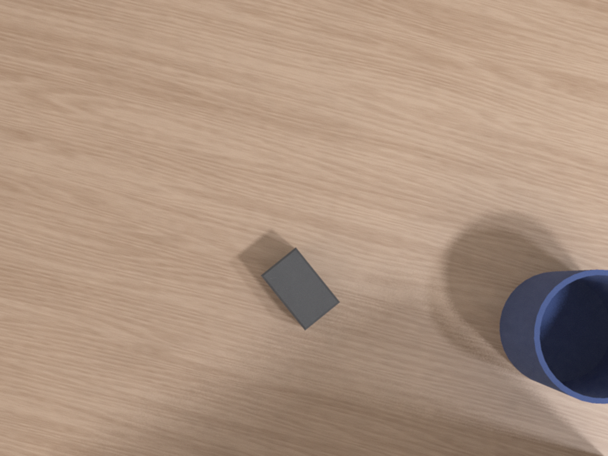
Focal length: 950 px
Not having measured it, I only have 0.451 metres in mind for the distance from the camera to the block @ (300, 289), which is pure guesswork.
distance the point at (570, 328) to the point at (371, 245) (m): 0.136
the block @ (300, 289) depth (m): 0.57
